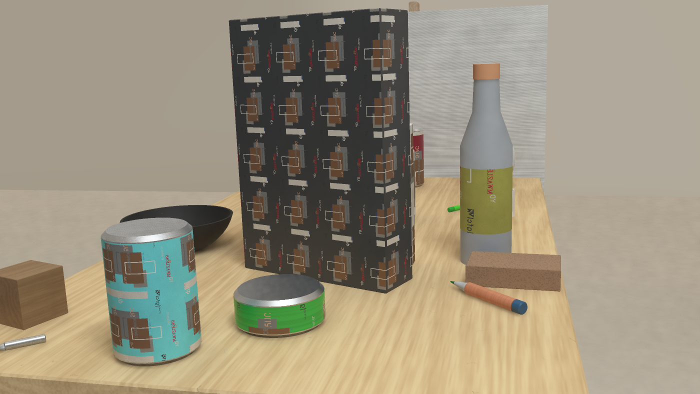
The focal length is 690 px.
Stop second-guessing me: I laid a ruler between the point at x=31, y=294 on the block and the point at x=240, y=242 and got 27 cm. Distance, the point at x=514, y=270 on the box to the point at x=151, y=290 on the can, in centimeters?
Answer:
30.3 cm.
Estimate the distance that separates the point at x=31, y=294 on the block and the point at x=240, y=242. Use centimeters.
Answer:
27 cm.
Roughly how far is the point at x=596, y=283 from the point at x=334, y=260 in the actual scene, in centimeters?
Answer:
231 cm.
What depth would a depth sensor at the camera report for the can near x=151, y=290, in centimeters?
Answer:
45.4 cm.
